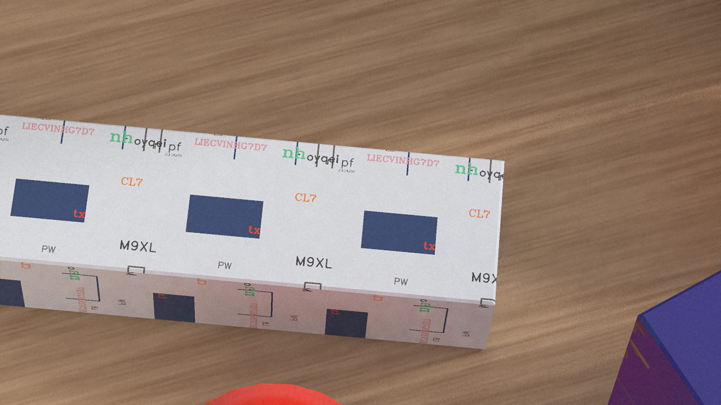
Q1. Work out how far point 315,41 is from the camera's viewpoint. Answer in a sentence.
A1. The depth of point 315,41 is 0.857 m.

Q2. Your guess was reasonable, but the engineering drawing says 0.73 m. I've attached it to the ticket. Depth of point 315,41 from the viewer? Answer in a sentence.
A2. The camera is separated from point 315,41 by 0.73 m.

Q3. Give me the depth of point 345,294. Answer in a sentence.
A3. The distance between the lens and point 345,294 is 0.669 m.

